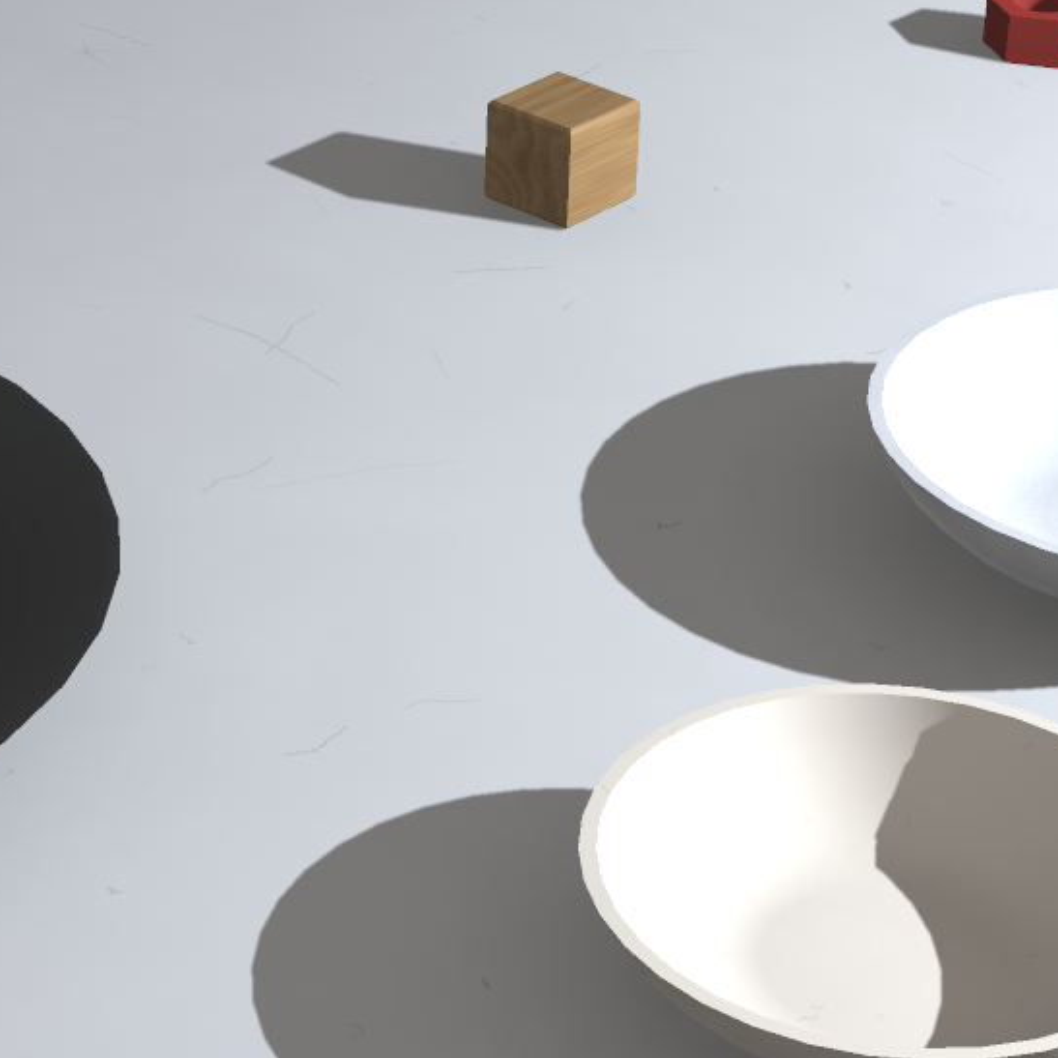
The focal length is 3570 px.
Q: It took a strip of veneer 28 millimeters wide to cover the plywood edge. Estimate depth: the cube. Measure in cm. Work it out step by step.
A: Real span ≈ 3.7 cm
Opposite edges: (485, 145), (638, 154)
Apparent span = √((638 - 485)² + (154 - 145)²) = 153 px
Distance from the camera = focal length × real span / apparent span = 3570 × 3.7 / 153 = 86.3 cm
